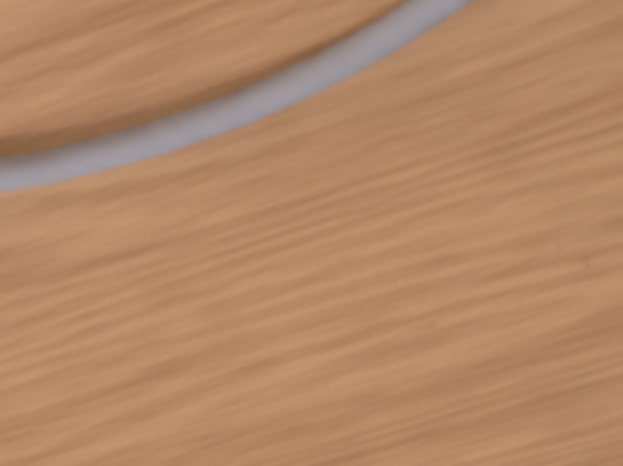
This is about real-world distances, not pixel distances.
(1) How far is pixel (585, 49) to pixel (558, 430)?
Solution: ~0.085 metres
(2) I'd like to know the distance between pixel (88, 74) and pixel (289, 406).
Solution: The distance is about 0.08 metres.
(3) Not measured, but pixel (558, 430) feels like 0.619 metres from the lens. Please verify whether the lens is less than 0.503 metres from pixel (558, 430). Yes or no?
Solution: Yes.
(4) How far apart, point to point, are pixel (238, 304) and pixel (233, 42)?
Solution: Estimated: 0.054 metres.
